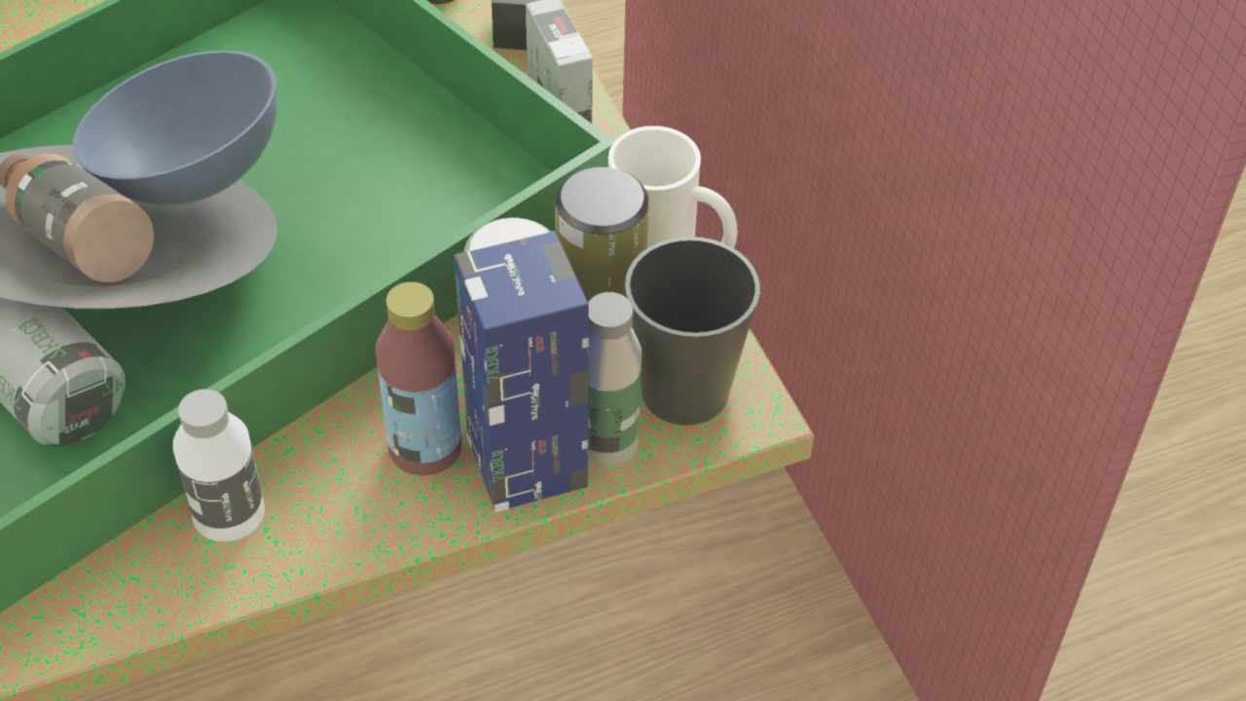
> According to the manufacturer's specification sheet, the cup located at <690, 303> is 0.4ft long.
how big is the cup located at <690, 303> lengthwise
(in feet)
It's 0.4ft long.
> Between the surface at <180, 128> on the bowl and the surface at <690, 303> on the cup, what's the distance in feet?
I get 1.3ft.
